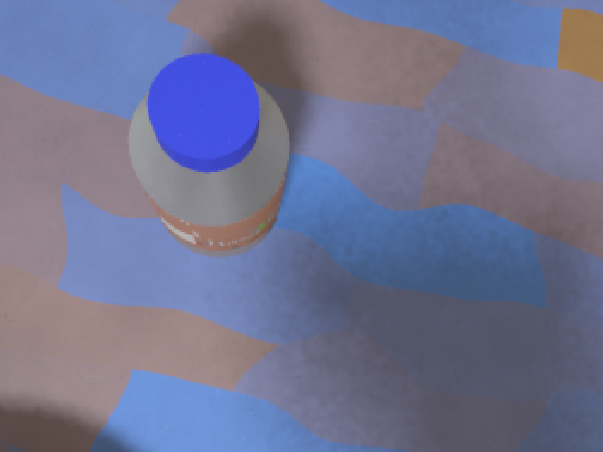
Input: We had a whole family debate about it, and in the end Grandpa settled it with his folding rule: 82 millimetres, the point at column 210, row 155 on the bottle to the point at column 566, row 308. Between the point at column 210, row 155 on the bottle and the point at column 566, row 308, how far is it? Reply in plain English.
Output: The answer is 82 millimetres.
